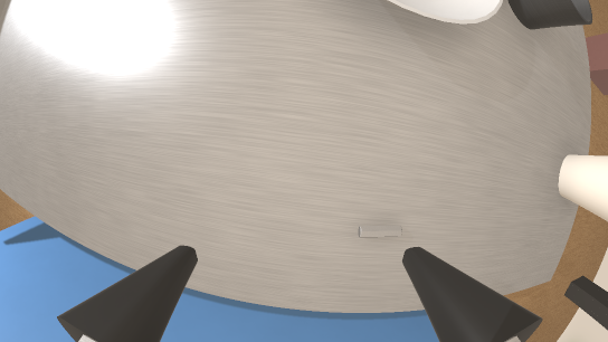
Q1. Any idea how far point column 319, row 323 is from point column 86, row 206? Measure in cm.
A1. 39.2

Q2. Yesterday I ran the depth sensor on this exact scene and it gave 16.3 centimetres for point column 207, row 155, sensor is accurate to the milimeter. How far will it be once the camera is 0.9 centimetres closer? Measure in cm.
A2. 15.4

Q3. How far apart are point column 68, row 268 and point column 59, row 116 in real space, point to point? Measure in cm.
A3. 37.3

